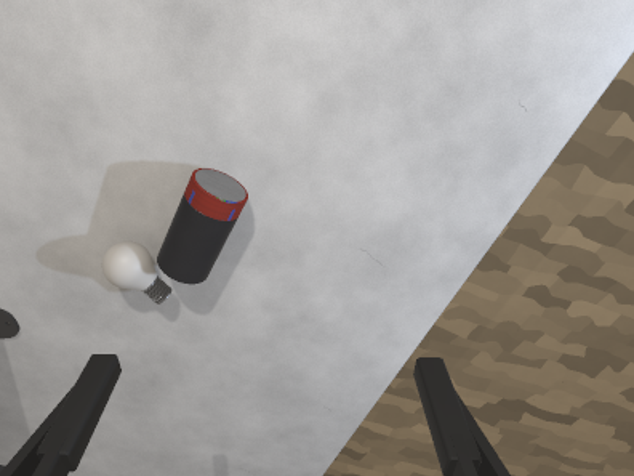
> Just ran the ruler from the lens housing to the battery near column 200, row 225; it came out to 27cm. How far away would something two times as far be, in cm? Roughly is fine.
54cm
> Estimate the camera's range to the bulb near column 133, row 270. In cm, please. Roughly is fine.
30cm
